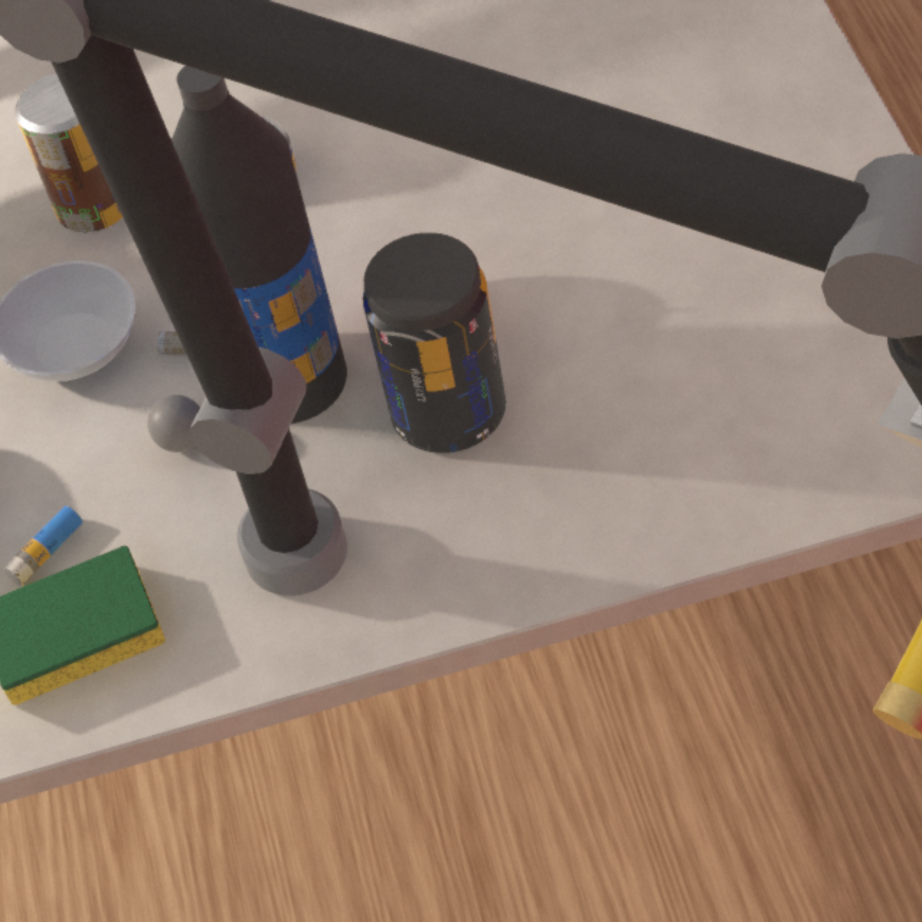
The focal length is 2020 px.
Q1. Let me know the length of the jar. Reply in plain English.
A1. It comes to about 0.16 metres.

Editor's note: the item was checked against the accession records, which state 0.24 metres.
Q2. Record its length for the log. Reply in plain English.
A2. No need to estimate: it's 0.24 metres.

